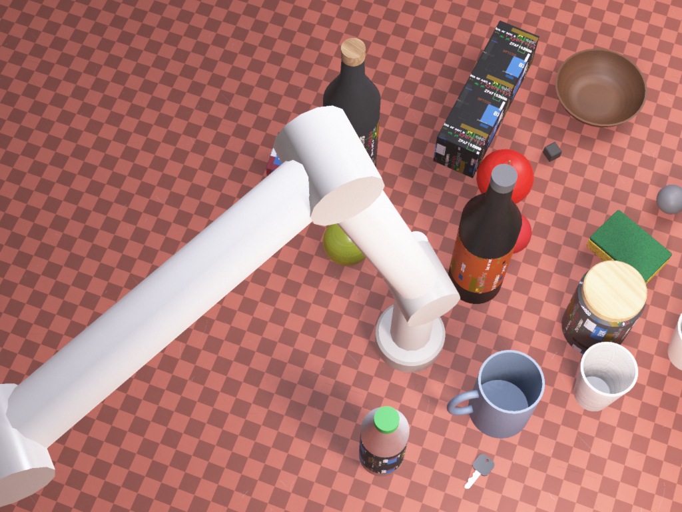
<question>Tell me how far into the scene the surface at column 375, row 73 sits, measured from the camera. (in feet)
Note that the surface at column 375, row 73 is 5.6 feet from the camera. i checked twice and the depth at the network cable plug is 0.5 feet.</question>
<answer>5.6 feet</answer>
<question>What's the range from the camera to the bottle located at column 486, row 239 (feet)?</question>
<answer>~4.5 feet</answer>
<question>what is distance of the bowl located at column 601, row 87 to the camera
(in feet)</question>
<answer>~5.6 feet</answer>
